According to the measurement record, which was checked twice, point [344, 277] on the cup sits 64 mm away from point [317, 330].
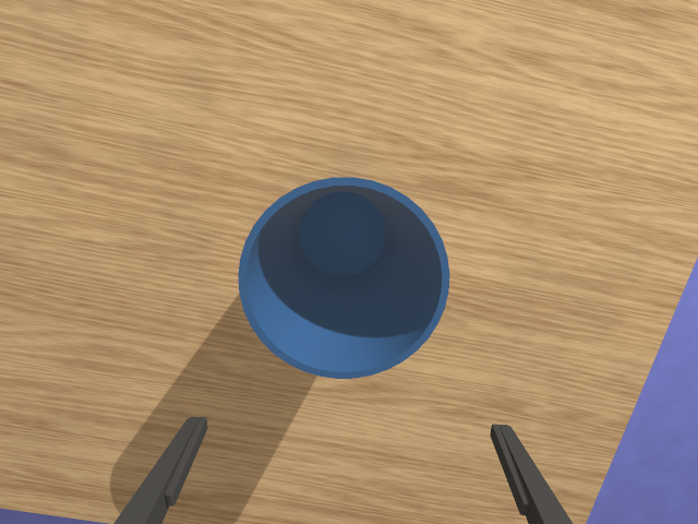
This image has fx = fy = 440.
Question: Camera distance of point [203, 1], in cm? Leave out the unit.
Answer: 23

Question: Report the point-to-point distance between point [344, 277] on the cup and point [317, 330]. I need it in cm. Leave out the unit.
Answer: 6.4

